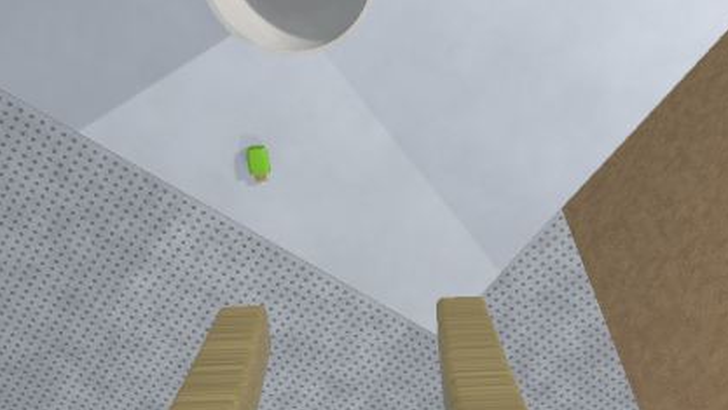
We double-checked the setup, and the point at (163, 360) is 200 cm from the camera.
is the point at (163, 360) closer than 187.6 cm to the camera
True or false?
False
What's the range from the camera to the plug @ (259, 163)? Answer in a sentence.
The depth of the plug @ (259, 163) is 61.8 cm.
